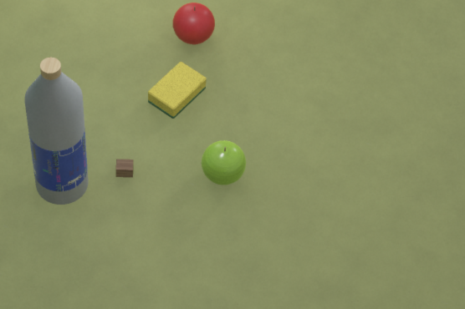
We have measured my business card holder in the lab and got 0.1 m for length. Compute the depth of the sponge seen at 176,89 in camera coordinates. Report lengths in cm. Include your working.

Physical size ≈ 9.7 cm
Endpoints: (158, 108), (195, 71)
Size in pixels = √((195 − 158)² + (108 − 71)²) = 52 px
Focal length ≈ 1140 px
Distance = focal length × physical size ÷ size in pixels = 1140 × 9.7 ÷ 52 = 212.7 cm
